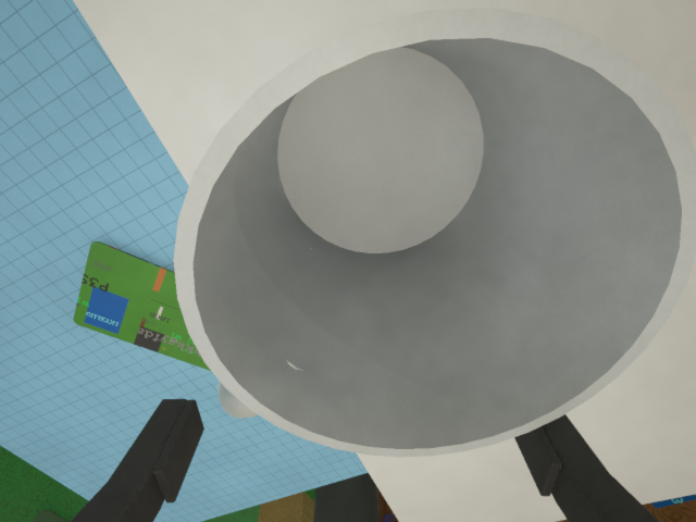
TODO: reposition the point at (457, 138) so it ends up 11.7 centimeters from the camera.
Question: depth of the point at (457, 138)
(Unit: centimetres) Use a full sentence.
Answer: The point at (457, 138) sits 14.1 cm from the camera.

